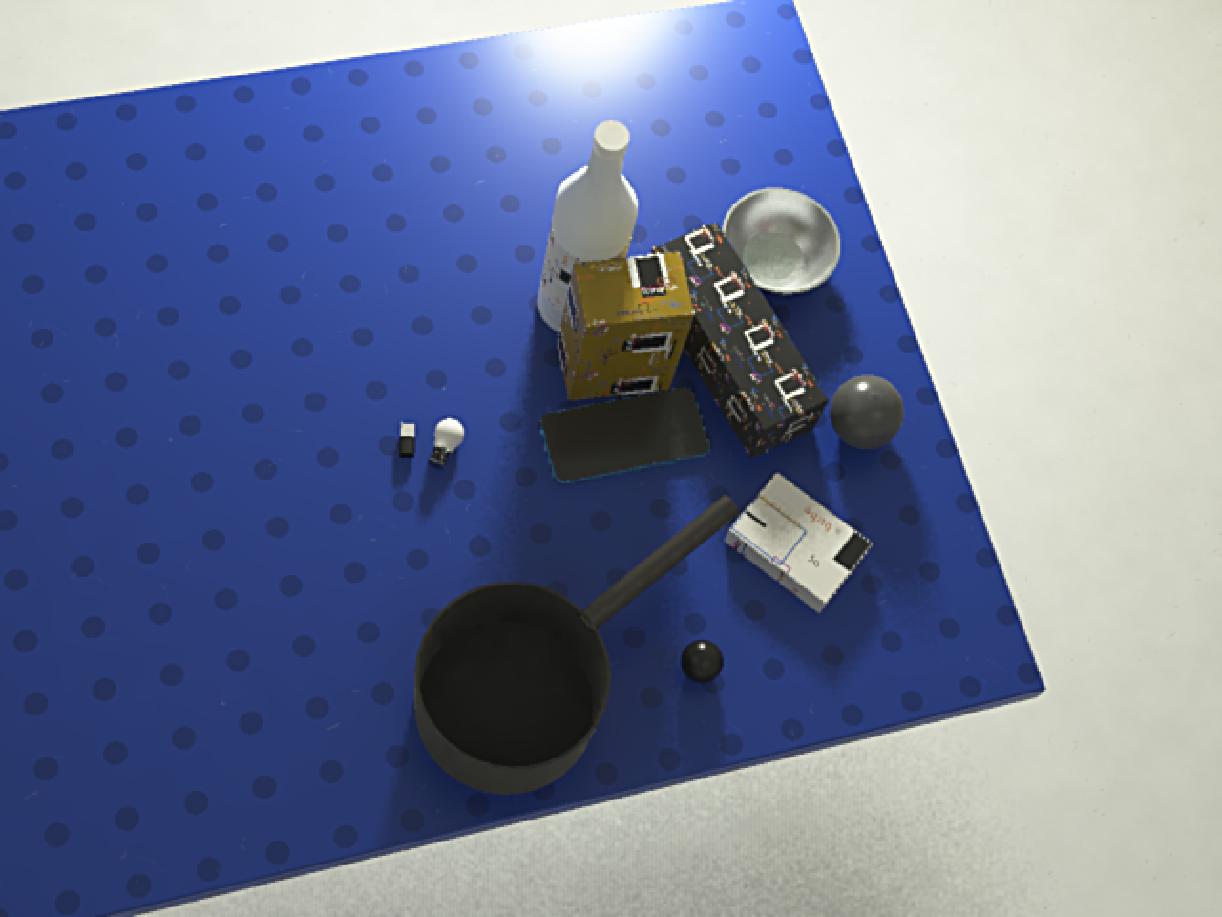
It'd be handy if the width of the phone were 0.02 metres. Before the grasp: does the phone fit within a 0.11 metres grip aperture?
Yep
